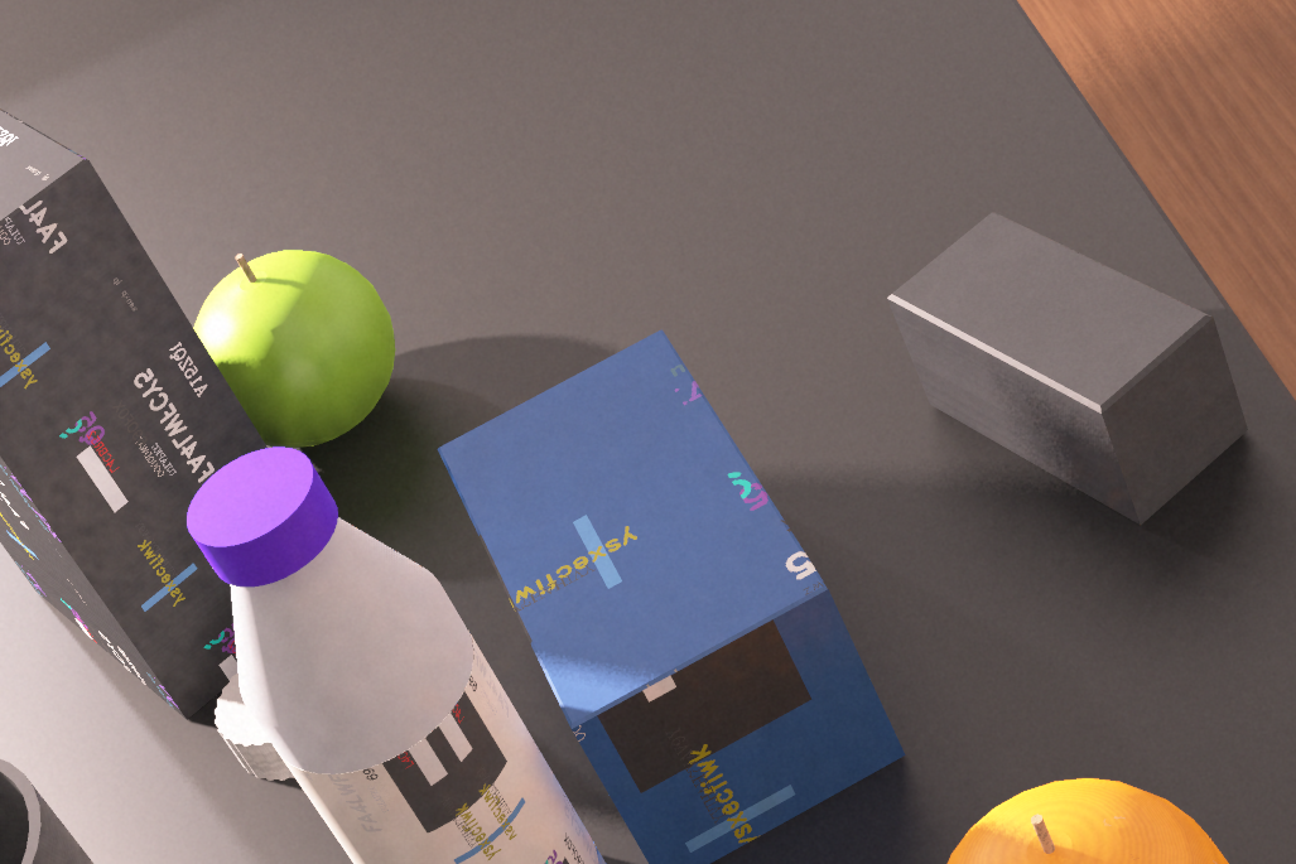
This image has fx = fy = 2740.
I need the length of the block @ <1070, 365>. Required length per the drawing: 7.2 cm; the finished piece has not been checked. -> About 9.9 cm.
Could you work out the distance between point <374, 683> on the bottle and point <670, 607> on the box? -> About 8.9 cm.
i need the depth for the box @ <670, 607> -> About 66.9 cm.
